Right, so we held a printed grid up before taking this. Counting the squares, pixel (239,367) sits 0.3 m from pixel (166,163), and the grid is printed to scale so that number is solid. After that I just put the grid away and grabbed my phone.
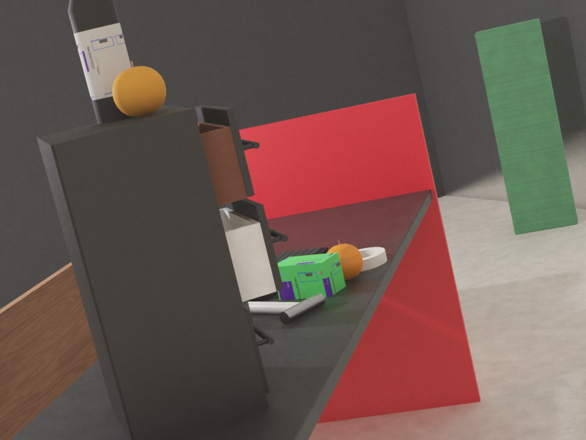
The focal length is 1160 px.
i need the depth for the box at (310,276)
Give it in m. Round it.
2.1
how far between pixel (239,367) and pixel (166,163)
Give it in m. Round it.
0.3
